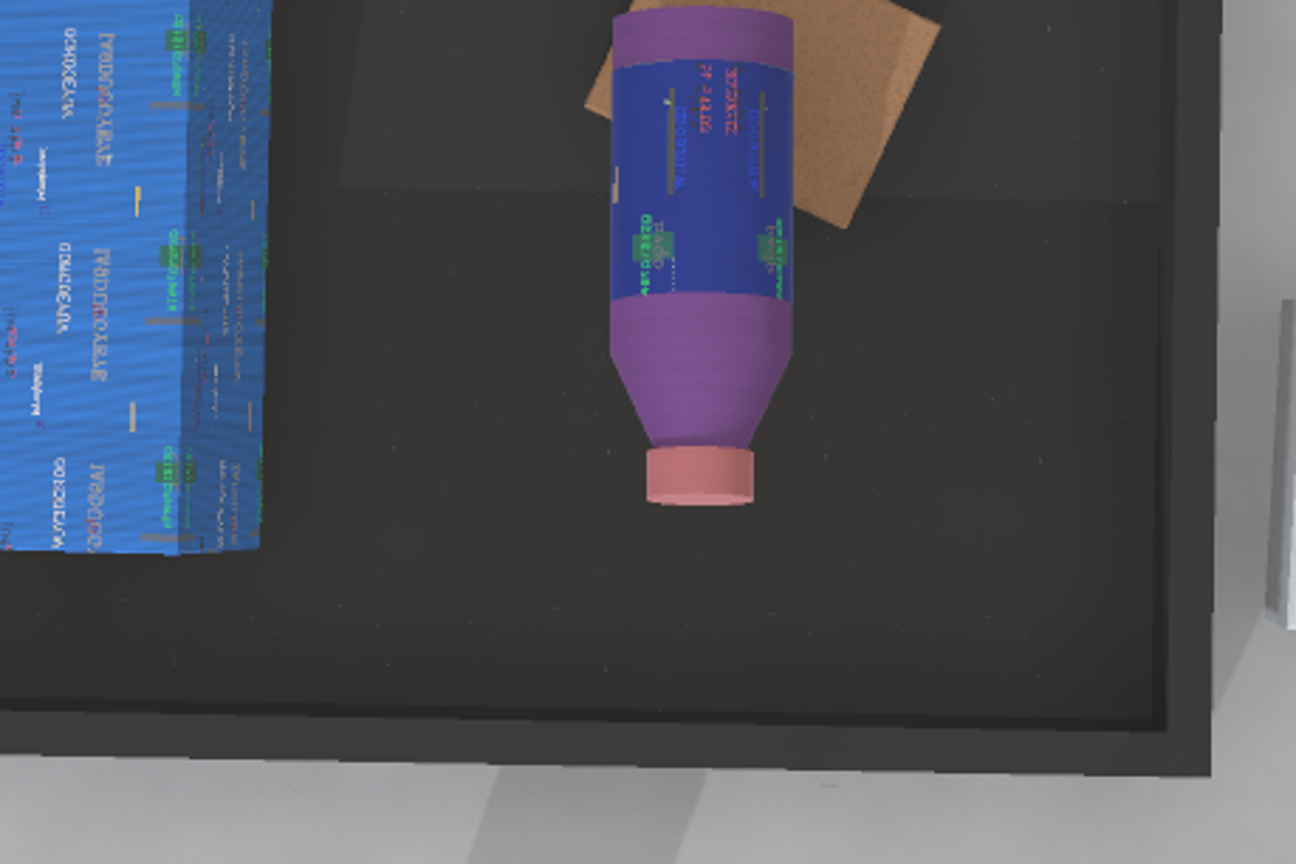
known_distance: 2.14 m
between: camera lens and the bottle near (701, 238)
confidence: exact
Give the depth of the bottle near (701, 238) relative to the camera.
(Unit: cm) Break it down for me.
Depth = 214.0 cm (as stated)
So the depth is 214.0 cm.
